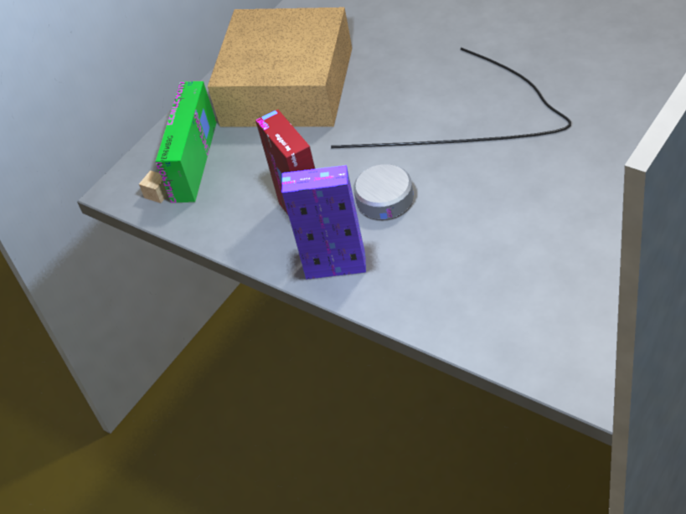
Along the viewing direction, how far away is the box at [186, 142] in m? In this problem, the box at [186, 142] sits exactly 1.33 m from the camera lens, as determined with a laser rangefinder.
1.33 m from the camera.
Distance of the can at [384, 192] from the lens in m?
It's 1.29 m away.
